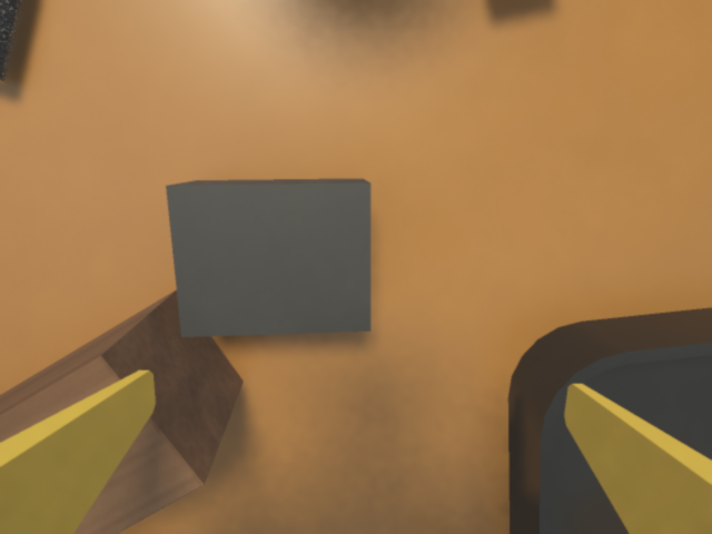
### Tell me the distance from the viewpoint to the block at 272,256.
14.7 cm

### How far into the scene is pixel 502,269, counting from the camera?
18.8 cm

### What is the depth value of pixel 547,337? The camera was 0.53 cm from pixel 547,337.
I think there's been a mix-up: it looks like 19.3 cm, not 0.53 cm.

